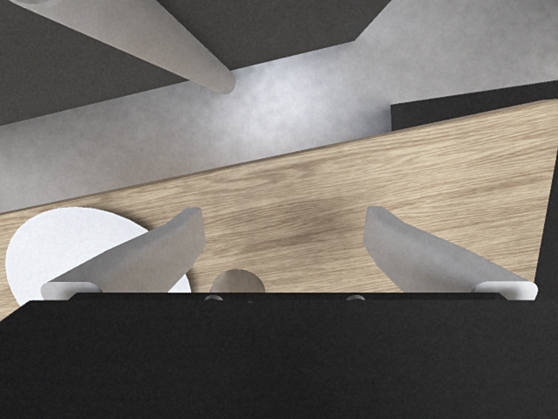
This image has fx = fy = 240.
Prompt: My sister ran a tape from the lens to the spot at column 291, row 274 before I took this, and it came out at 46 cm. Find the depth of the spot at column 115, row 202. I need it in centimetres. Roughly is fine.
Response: 41

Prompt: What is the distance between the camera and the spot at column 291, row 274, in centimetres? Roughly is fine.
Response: 46

